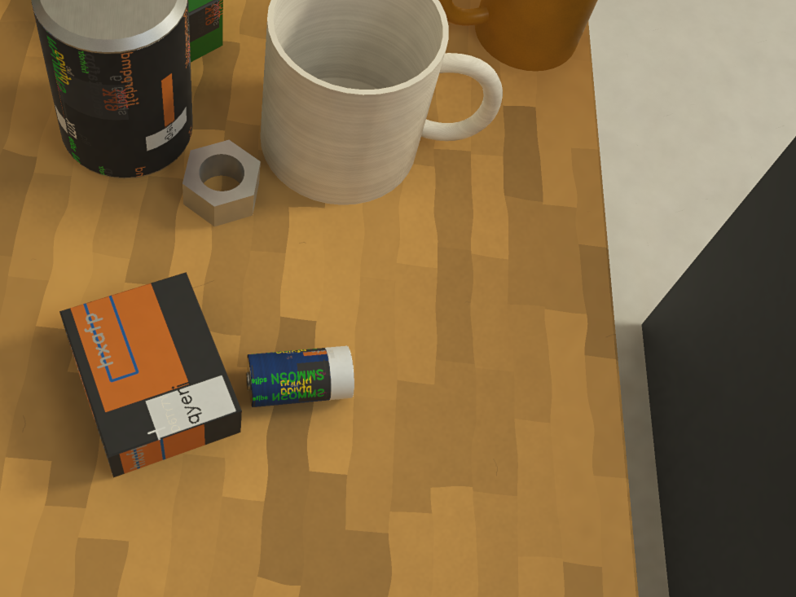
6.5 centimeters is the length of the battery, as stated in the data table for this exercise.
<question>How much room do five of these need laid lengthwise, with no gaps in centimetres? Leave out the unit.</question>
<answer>32.5</answer>
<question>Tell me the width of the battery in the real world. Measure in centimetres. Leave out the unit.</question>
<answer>3.1</answer>
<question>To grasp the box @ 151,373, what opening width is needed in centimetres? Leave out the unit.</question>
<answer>8</answer>
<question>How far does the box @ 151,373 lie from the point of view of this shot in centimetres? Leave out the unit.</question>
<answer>59.5</answer>
